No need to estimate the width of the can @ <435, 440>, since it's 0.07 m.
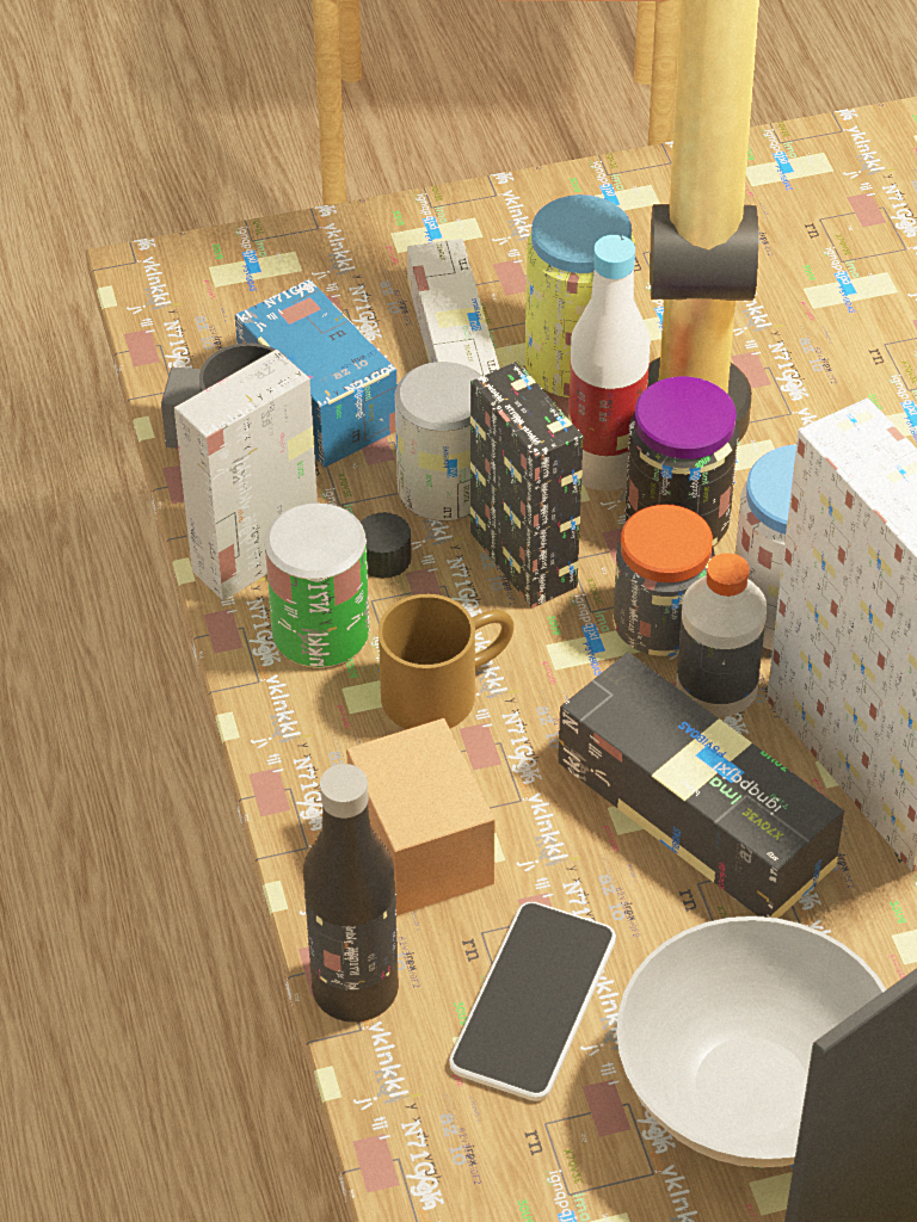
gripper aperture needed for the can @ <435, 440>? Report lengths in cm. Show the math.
True span = 7.0 cm (your figure)
There's nothing to calculate: the width is 7.0 cm.
